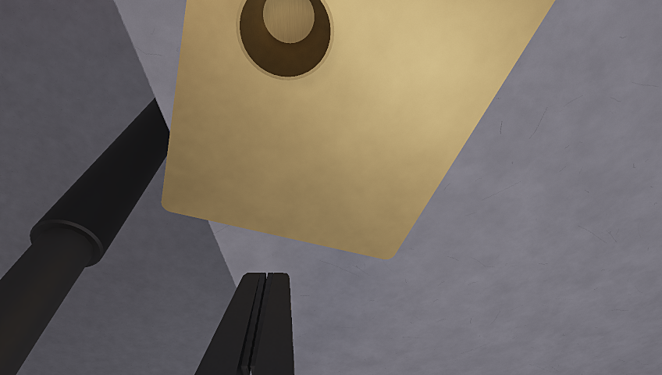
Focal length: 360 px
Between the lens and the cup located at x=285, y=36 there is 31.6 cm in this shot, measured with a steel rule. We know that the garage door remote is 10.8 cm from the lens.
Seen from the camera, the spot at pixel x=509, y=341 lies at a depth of 62.3 cm.
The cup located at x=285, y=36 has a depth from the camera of 31.6 cm.
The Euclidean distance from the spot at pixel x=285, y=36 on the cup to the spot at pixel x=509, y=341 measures 61.4 cm.
